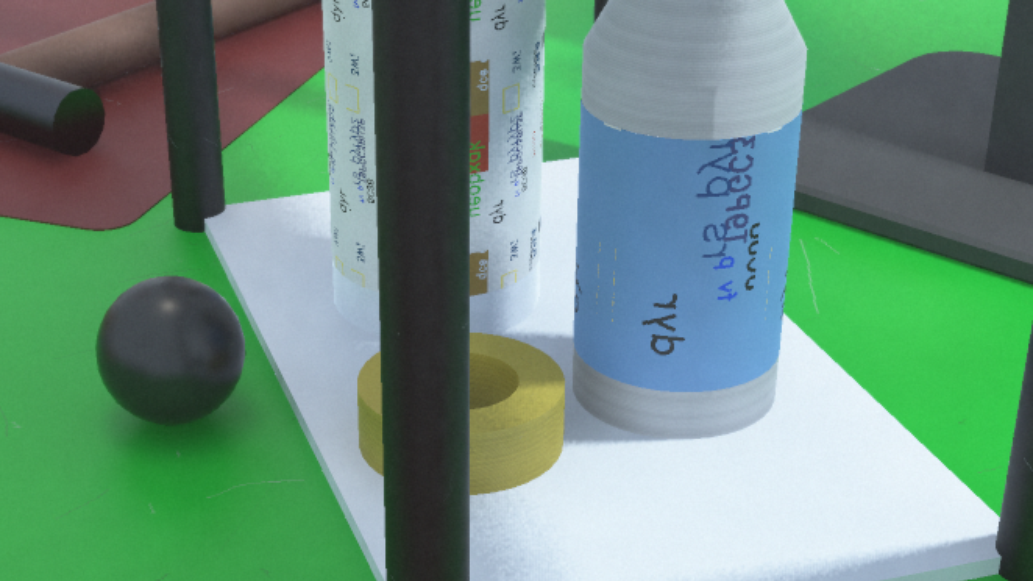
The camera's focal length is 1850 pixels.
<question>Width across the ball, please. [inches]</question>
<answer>Close to 1.6 inches.</answer>
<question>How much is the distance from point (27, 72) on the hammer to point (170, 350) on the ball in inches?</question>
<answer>It's about 10 inches.</answer>
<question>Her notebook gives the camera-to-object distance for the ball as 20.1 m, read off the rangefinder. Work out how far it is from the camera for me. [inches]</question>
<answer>It looks closer to 20.1 inches, so I'd double-check that 20.1 m.</answer>
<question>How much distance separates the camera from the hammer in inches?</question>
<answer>28.5 inches from the camera.</answer>
